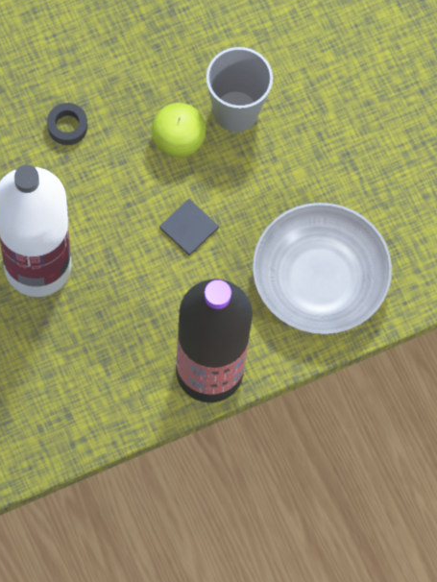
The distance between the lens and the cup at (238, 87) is 2.99 m.
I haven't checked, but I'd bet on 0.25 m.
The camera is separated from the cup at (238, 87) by 2.99 m.
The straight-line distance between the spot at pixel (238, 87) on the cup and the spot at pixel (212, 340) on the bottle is 0.49 m.
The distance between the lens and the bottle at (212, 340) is 2.63 m.
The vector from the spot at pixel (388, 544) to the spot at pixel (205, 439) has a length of 0.35 m.
